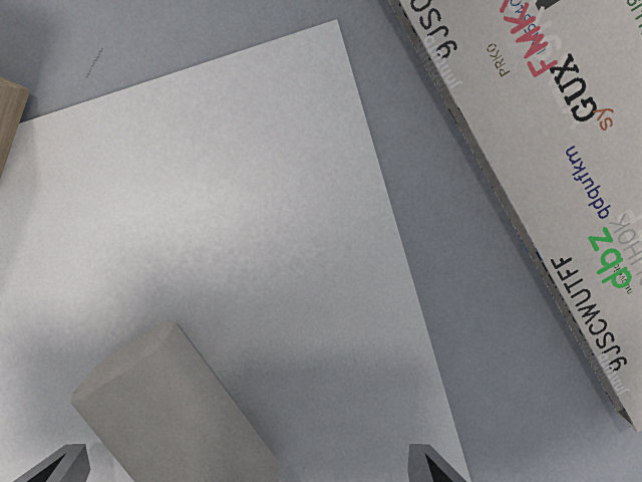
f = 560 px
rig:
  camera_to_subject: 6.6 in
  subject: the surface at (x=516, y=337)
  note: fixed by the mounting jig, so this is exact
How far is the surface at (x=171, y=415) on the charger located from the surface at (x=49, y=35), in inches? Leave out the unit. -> 4.1
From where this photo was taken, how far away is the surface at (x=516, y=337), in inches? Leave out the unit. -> 6.6
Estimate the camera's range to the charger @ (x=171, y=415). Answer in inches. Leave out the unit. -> 5.5
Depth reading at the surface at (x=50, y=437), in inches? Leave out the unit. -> 6.5
